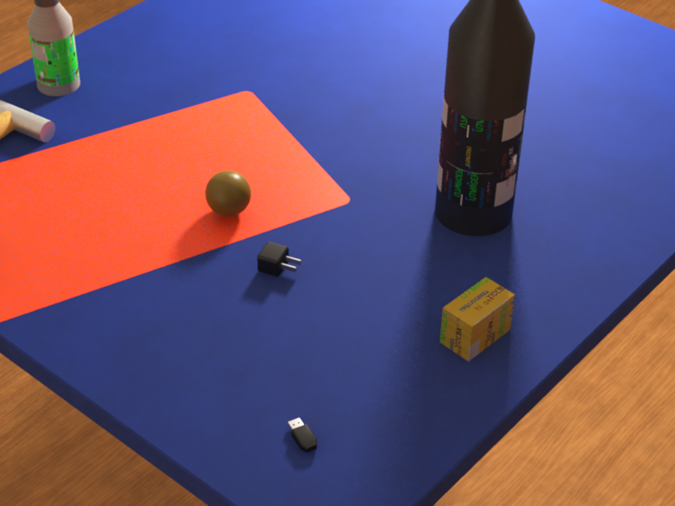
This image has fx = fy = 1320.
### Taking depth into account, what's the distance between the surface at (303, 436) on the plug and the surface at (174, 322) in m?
0.21 meters

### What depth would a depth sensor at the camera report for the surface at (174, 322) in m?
1.36 meters

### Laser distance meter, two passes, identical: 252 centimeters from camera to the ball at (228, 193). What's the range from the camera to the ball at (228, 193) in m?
2.52 meters

